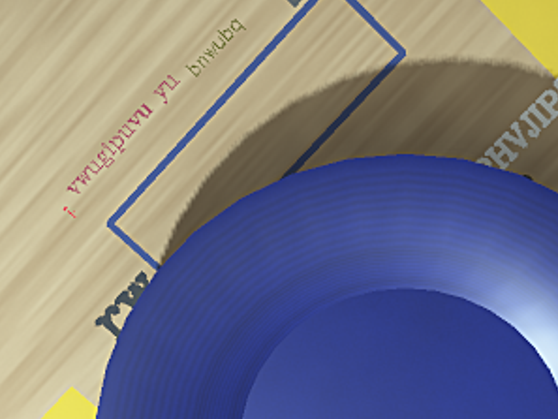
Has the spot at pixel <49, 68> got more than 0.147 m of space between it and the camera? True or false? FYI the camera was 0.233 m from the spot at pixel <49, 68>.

true

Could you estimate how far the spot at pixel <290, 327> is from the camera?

0.228 m

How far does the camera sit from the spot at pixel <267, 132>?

0.229 m

